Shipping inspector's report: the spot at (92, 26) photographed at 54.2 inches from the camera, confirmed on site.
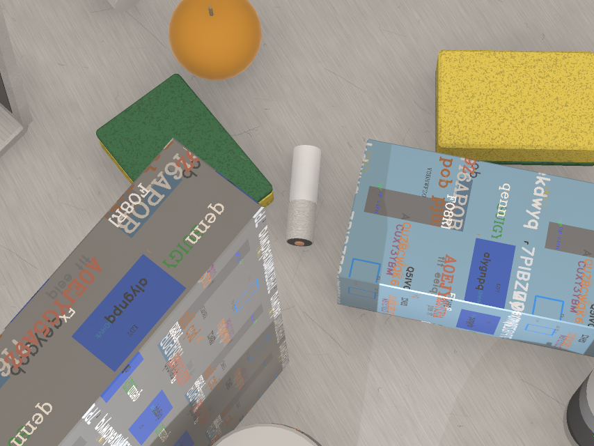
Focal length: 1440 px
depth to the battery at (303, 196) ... 50.8 inches.
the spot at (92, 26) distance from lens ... 54.2 inches.
